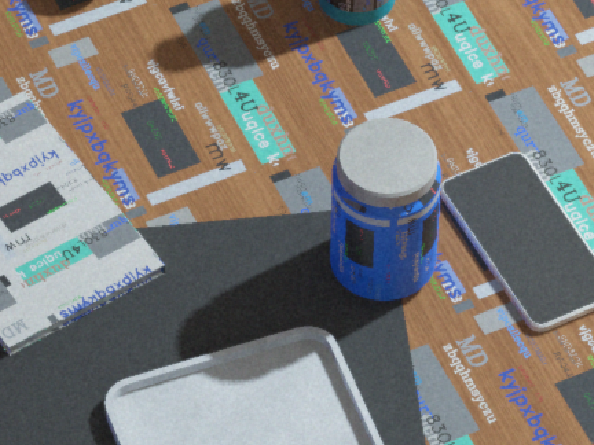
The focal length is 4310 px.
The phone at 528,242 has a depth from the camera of 299 cm.
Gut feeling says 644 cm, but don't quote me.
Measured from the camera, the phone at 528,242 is 299 cm away.
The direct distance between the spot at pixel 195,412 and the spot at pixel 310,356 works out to 9 cm.
